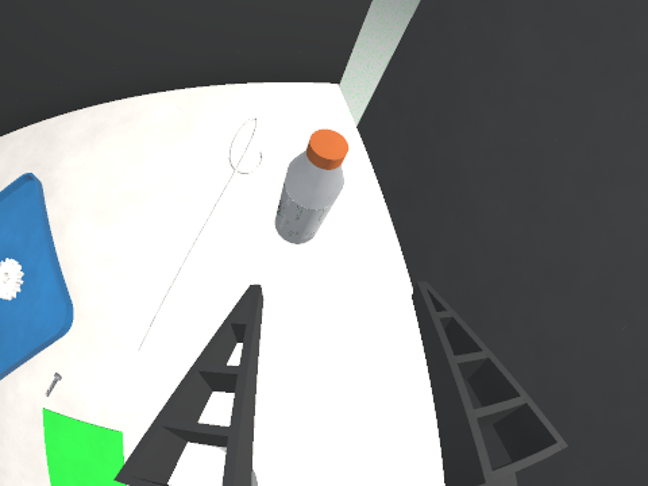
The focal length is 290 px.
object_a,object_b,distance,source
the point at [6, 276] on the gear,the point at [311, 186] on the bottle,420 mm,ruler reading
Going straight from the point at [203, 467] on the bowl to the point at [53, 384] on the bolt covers 201 mm.
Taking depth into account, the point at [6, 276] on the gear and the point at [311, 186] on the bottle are 420 mm apart.
